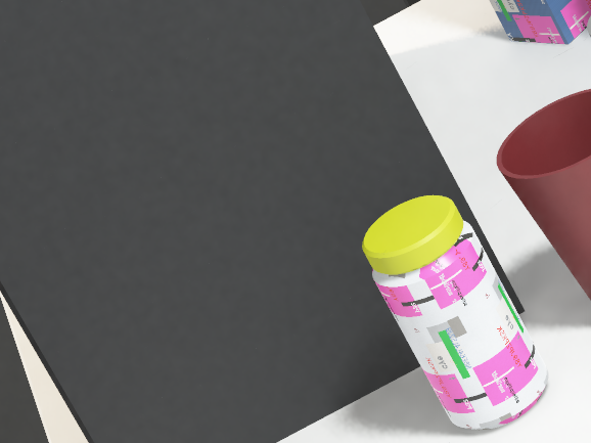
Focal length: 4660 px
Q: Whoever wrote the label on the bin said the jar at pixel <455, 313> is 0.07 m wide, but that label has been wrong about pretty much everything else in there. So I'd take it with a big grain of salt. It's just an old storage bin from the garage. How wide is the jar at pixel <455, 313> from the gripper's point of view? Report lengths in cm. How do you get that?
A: Distance from the camera ≈ 255.8 cm
Edge pixels: (405, 339), (503, 287)
Span in the image = √((503 - 405)² + (339 - 287)²) = 111 px
Physical span = distance from the camera · span in the image / focal length = 255.8 · 111 / 4660 = 6.1 cm
